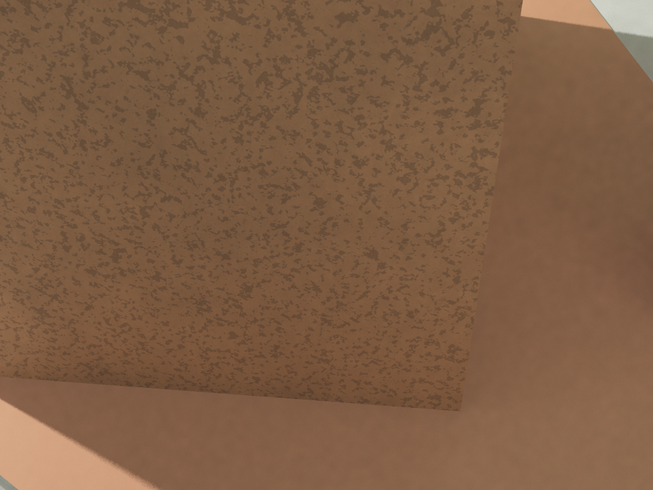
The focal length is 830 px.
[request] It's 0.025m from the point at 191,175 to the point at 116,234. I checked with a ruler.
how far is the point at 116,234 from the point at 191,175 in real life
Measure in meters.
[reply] 0.025
